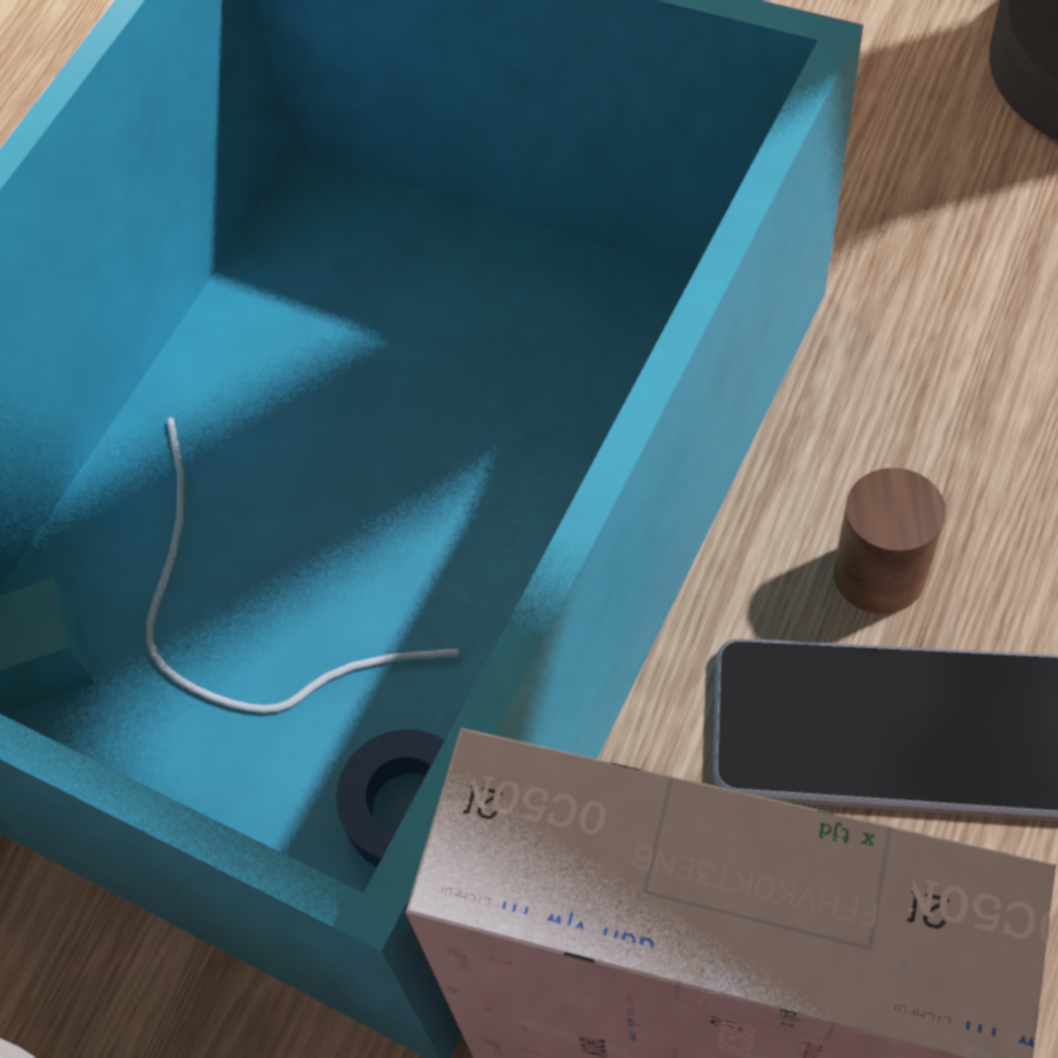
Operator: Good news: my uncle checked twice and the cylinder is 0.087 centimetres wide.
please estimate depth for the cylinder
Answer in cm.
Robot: It's about 64.6 centimetres away.
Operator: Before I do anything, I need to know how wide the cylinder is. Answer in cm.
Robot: Roughly 3.7 centimetres. The 0.087 centimetres figure must have the wrong number or unit.
